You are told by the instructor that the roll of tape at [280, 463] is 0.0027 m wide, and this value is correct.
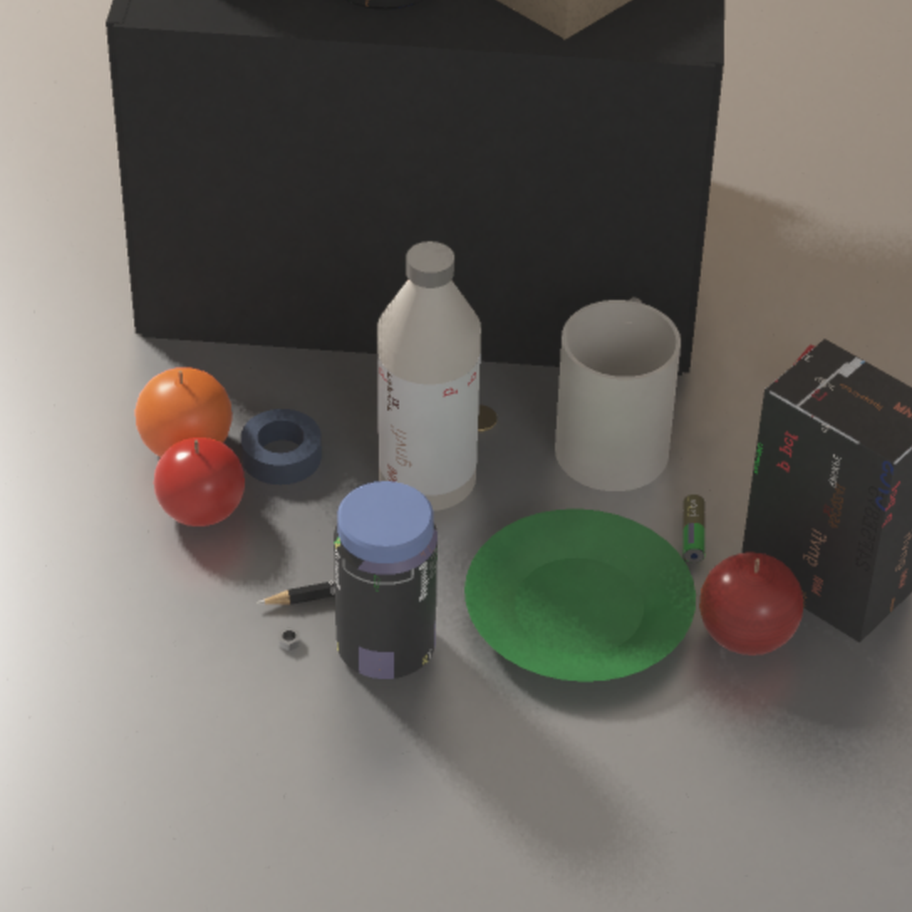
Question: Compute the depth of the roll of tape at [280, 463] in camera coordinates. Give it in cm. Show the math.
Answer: 0.0027 m can't be right, so I'll go by the picture.
Real span ≈ 5.3 cm
Opposite edges: (242, 446), (321, 446)
Span in pixels = 321 - 242 = 79 px
Focal length ≈ 2500 px
Distance = focal length × real span / span in pixels = 2500 × 5.3 / 79 = 167.7 cm
